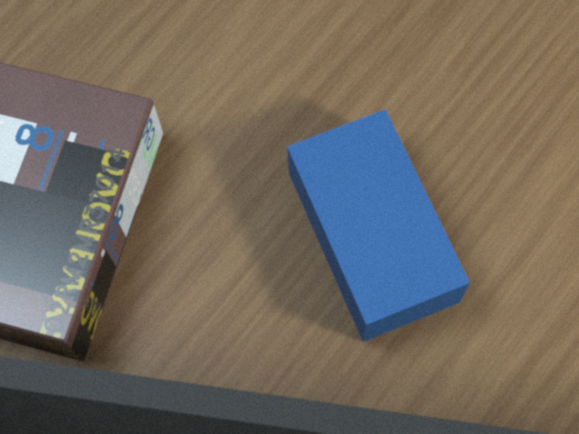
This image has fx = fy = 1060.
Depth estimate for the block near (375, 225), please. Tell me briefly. Roughly 34.8 centimetres.
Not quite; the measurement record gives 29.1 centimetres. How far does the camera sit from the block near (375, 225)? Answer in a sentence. It's 29.1 centimetres.
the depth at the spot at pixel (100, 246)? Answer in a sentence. It's 28.7 centimetres away.
